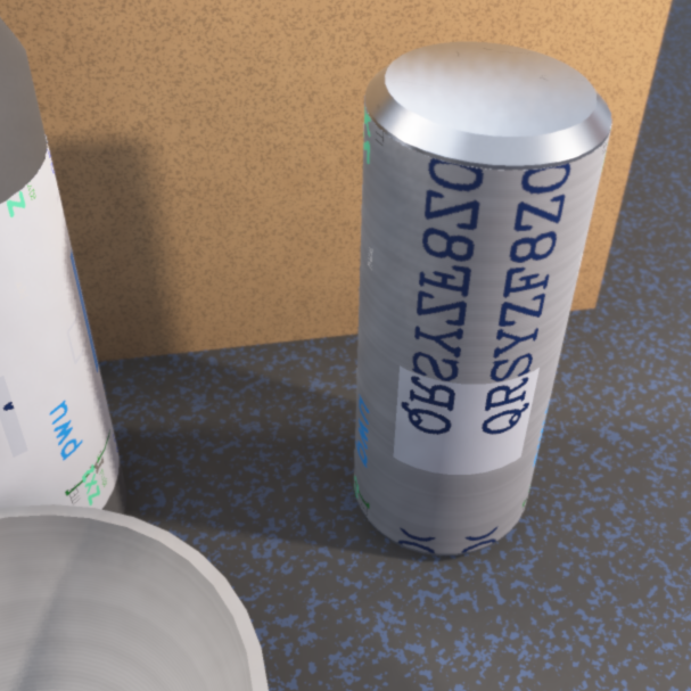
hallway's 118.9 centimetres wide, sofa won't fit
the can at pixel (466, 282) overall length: 13.7 centimetres.
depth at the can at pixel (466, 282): 18.7 centimetres.
